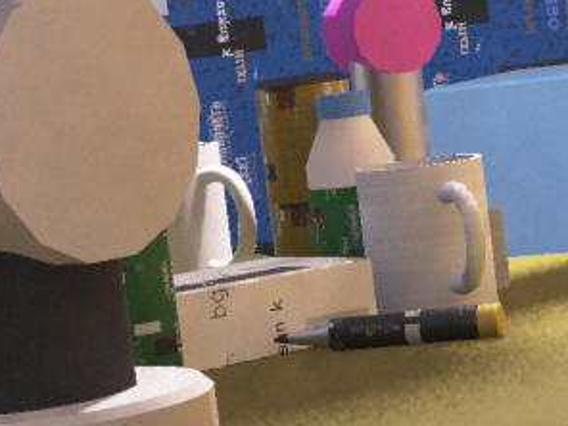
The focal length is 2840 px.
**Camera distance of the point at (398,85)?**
Around 165.1 centimeters

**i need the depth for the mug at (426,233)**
Around 147.5 centimeters

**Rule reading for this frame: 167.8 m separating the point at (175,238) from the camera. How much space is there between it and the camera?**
I think there's been a mix-up: it looks like 167.8 centimeters, not 167.8 m.

